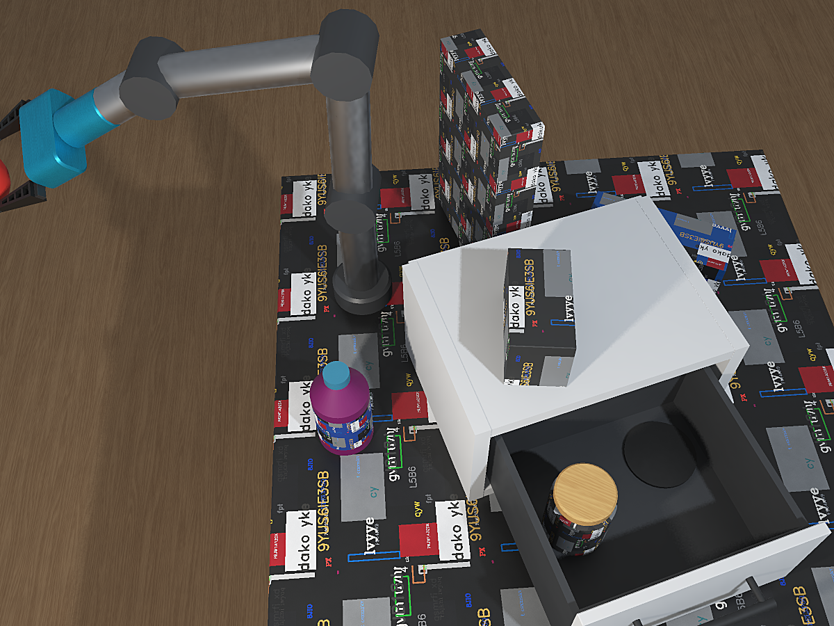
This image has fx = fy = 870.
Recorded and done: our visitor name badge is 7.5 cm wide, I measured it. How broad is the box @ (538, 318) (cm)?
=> 7
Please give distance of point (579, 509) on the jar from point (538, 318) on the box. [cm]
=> 20
